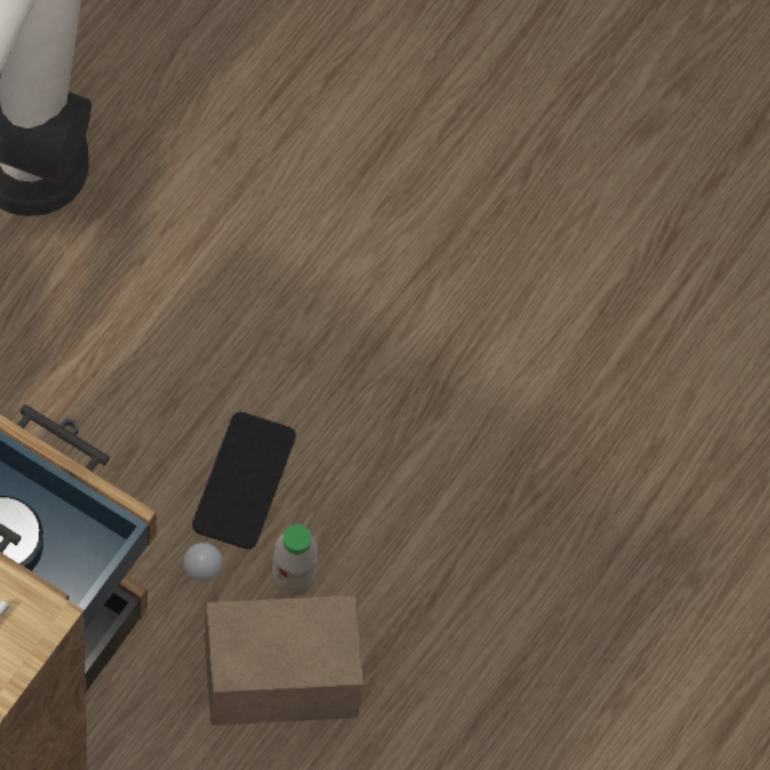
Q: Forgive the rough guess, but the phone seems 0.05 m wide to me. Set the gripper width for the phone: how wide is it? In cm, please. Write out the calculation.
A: Depth: about 426.7 cm
Edge pixels: (212, 468), (275, 491)
Apparent size = sqrt((275 - 212)^2 + (491 - 468)^2) = 67 px
Focal length: about 3860 px
Physical size = depth * apparent size / focal length = 426.7 * 67 / 3860 = 7.4 cm
